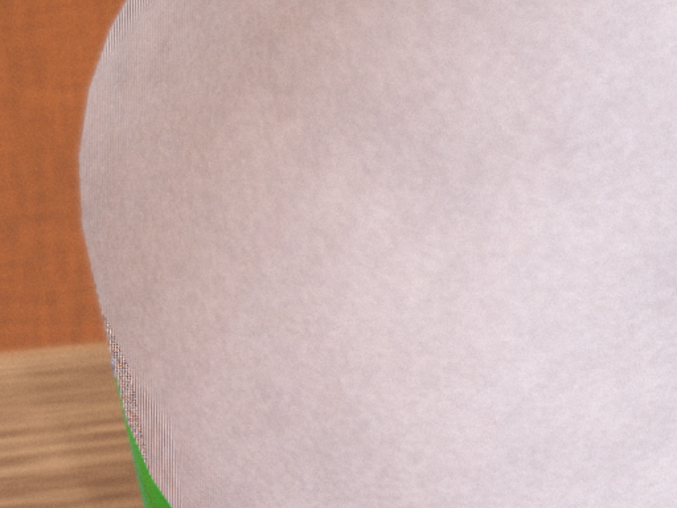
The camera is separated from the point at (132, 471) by 13.8 inches.
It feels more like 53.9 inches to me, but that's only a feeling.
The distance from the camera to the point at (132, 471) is 13.8 inches.
